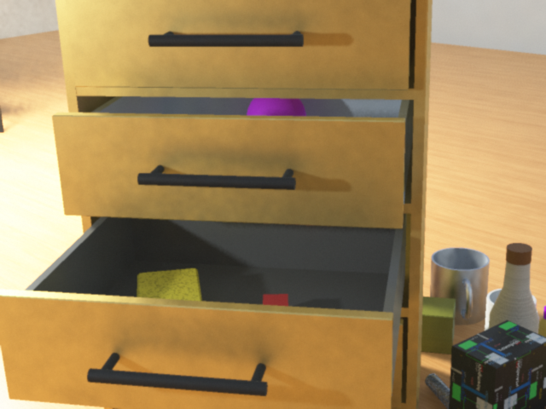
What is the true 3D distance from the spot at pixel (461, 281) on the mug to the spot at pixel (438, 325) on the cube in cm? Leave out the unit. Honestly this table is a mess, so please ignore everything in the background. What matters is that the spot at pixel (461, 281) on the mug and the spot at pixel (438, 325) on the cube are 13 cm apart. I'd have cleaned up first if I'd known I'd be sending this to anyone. 13
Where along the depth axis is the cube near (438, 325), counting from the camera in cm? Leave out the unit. 155.9
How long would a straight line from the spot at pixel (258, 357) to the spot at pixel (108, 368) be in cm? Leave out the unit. 15.2
